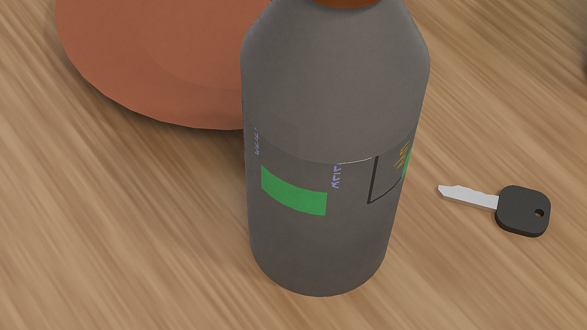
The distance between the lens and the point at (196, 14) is 397mm.
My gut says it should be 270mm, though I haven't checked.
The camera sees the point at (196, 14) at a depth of 397mm.
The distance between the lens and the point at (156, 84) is 362mm.
